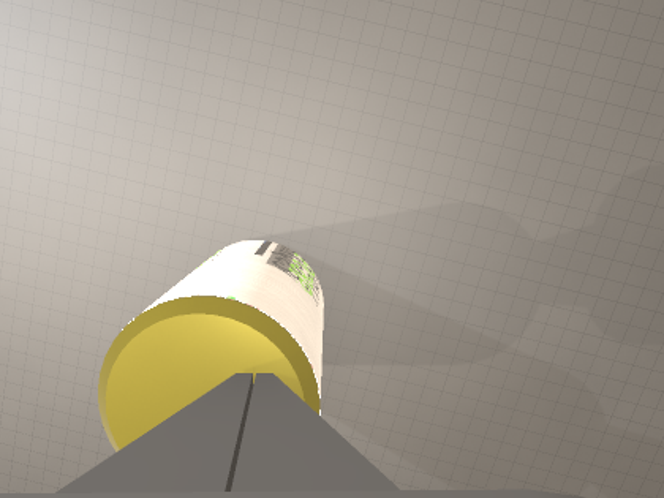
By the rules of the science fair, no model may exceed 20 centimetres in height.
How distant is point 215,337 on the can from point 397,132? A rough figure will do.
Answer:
about 15 centimetres
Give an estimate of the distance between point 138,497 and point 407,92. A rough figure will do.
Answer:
about 23 centimetres
